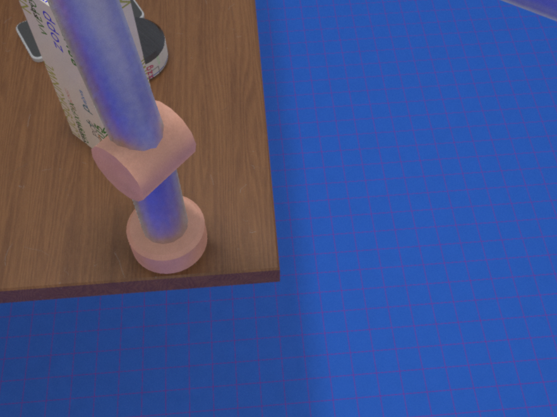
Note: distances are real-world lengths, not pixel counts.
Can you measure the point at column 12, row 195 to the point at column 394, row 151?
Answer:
101.8 cm
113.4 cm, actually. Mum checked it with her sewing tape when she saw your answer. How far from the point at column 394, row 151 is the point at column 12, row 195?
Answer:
113.4 cm
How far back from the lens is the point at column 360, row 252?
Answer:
163.3 cm
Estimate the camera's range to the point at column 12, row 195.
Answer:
84 cm
